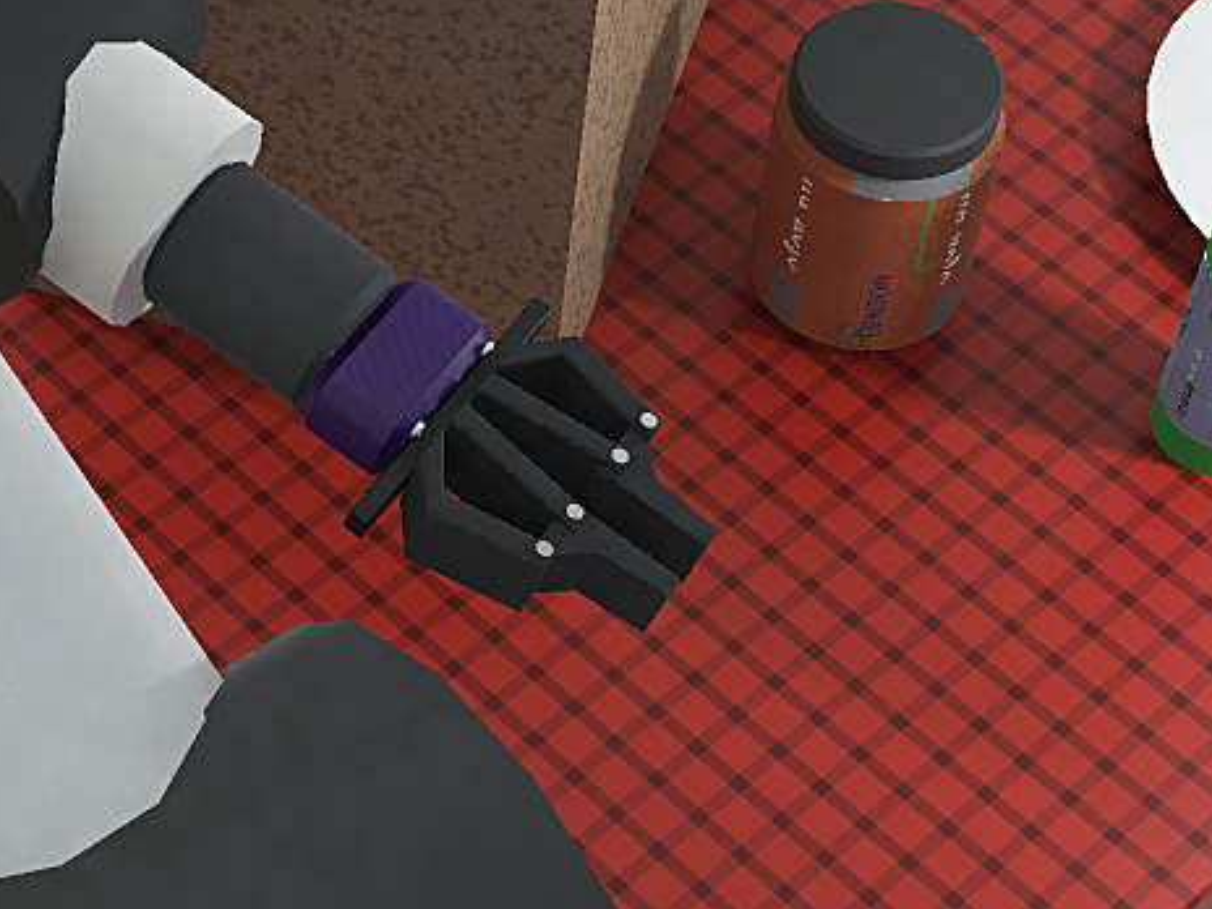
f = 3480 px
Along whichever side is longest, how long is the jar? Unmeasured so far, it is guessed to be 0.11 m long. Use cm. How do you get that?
Depth ~ 119.1 cm
Endpoints: (844, 345), (912, 7)
Apparent size = sqrt((912 - 844)**2 + (345 - 7)**2) = 345 px
True size = depth * apparent size / focal length = 119.1 * 345 / 3480 = 11.8 cm
